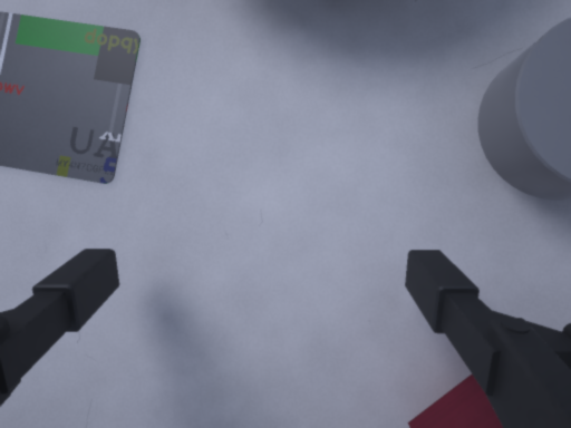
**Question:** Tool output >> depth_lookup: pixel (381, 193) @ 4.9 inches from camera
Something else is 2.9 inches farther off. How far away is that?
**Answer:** It works out to 7.8 inches.

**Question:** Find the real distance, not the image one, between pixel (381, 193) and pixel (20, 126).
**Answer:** I get 4.8 inches.

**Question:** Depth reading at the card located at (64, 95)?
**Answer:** 5.2 inches from the camera.

